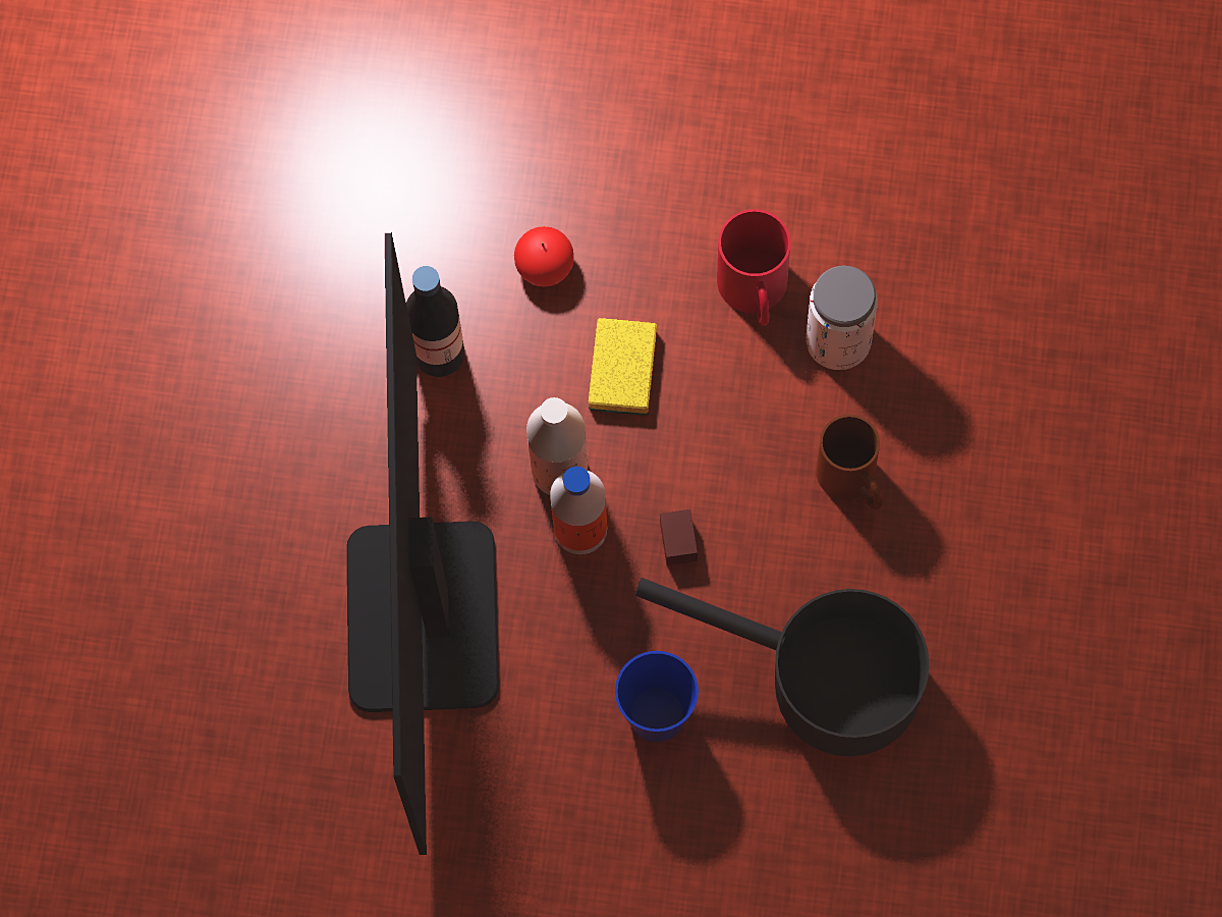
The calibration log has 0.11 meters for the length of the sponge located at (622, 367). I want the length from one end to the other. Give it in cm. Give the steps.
True size = 11.0 cm, as given
So the length is 11.0 cm.
